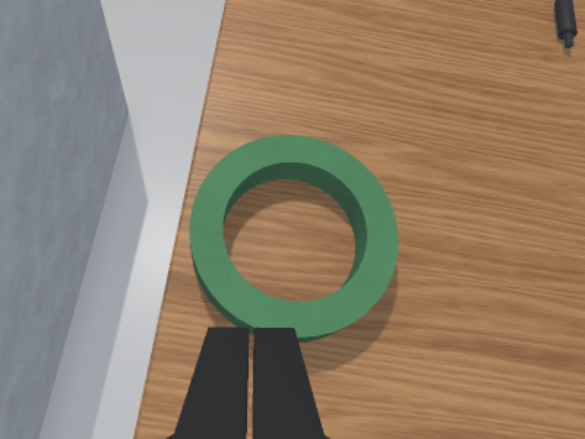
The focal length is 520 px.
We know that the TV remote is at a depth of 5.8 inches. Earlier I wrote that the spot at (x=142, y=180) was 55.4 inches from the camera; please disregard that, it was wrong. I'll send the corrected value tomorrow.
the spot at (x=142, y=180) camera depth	47.1 inches
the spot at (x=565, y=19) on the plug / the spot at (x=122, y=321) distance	38.3 inches
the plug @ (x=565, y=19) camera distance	14.6 inches
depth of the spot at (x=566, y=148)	13.7 inches
